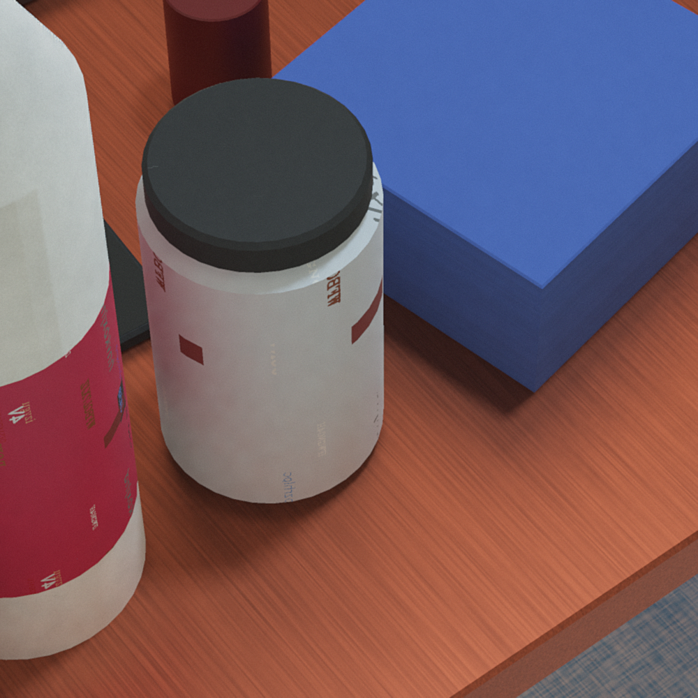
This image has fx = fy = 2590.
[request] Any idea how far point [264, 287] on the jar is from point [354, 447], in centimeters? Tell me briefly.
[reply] The distance is about 11 cm.
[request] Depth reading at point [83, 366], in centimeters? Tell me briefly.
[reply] Looks like 79.9 cm.
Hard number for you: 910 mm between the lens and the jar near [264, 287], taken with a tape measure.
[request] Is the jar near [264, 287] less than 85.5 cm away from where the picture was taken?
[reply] no
